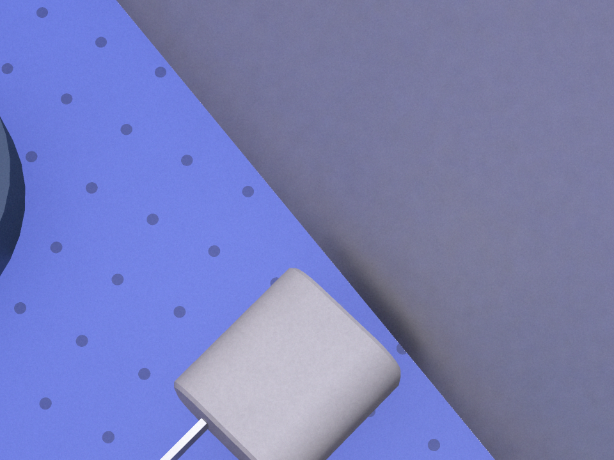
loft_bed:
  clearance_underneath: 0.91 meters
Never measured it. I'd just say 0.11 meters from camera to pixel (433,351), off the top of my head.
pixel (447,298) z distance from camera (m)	0.3
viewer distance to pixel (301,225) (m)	0.37
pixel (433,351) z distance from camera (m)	0.34
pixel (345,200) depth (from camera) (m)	0.32
